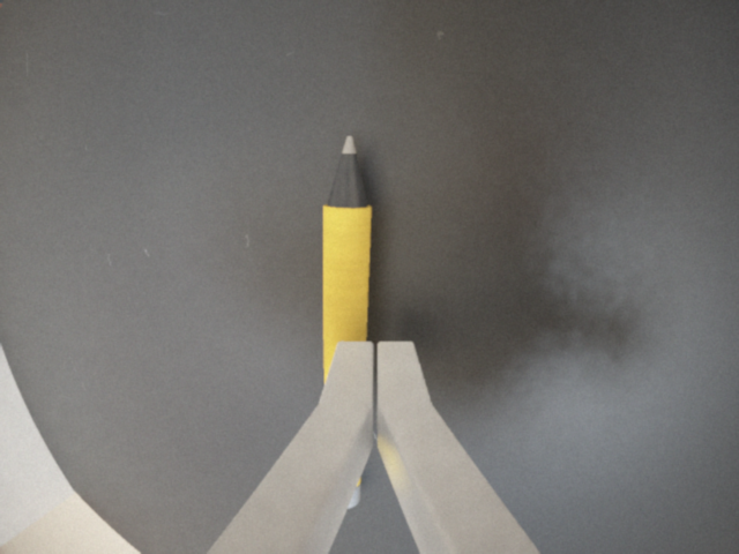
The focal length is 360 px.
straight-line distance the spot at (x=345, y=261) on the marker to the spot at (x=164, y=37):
12 centimeters
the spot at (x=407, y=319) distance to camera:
9 centimeters
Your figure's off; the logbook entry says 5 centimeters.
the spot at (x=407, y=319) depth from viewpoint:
5 centimeters
